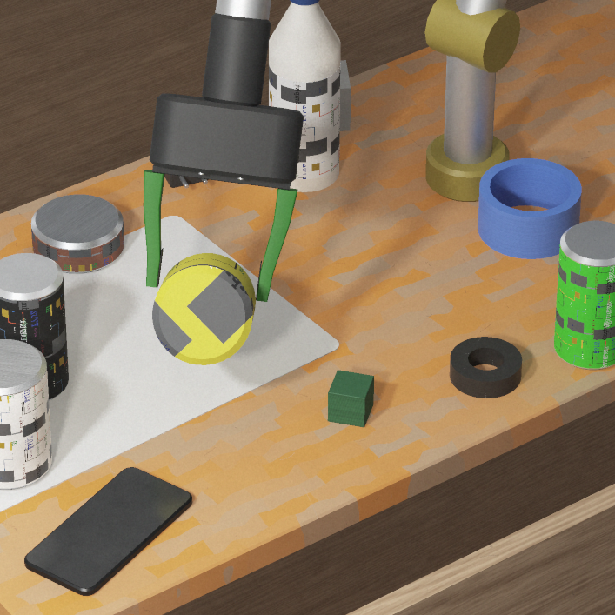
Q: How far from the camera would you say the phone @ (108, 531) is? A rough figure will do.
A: about 2.6m
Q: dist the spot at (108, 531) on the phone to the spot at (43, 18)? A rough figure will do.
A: about 2.3m
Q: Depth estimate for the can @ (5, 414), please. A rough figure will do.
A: about 2.6m
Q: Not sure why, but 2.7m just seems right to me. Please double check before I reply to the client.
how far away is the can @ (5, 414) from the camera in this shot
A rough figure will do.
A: about 2.6m
